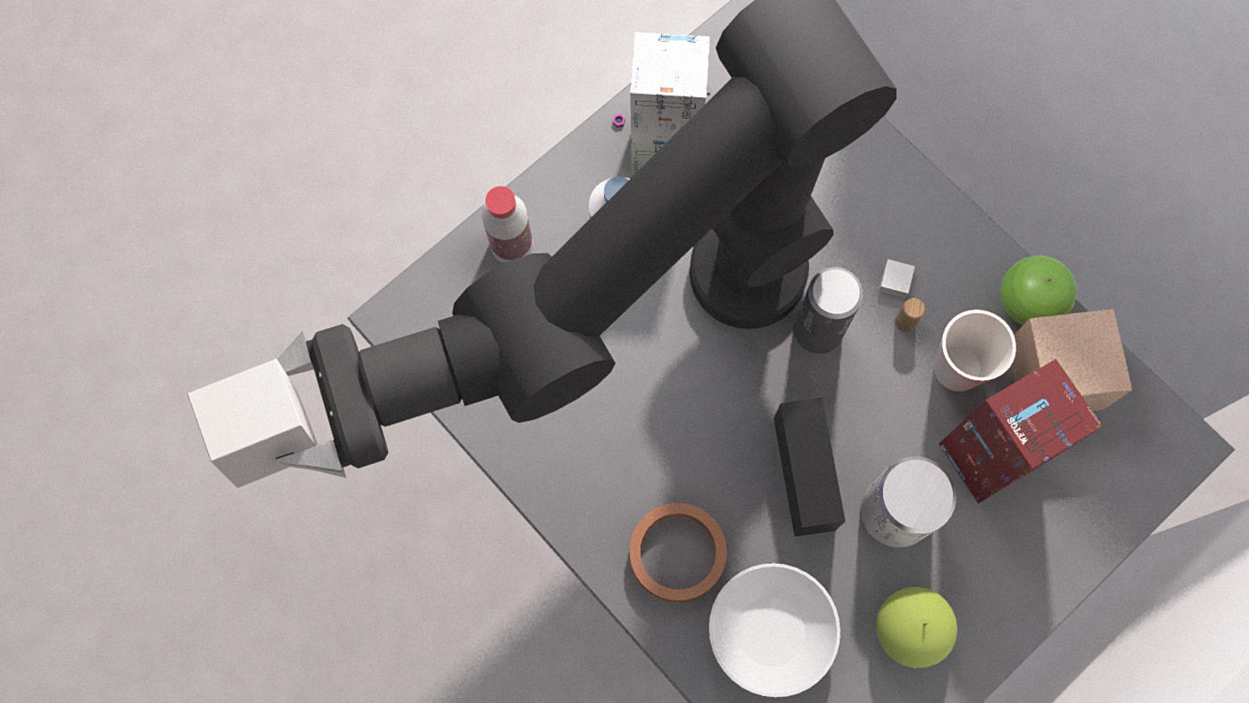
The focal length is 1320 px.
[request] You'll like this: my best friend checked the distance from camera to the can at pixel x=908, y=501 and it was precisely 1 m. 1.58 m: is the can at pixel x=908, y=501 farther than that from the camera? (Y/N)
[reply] N
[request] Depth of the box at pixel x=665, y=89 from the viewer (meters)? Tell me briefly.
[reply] The box at pixel x=665, y=89 sits 1.02 m from the camera.
